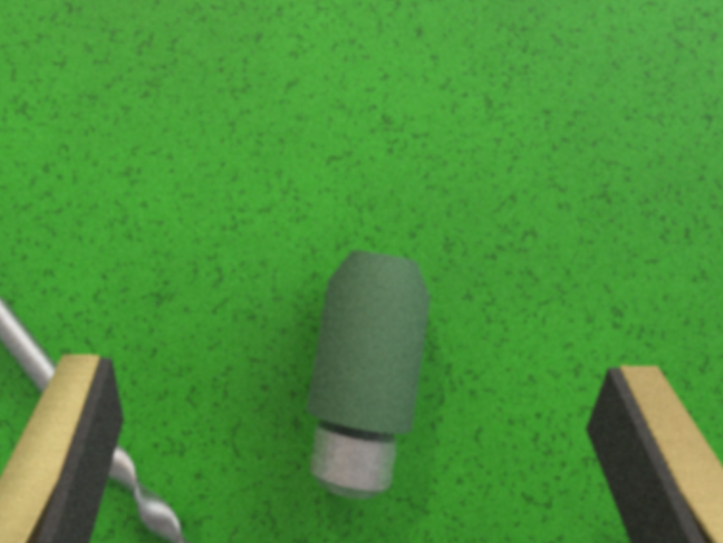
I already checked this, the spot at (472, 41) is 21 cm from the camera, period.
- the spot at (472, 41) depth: 21 cm.
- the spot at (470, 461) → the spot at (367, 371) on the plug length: 5.1 cm.
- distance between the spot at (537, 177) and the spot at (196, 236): 10.4 cm.
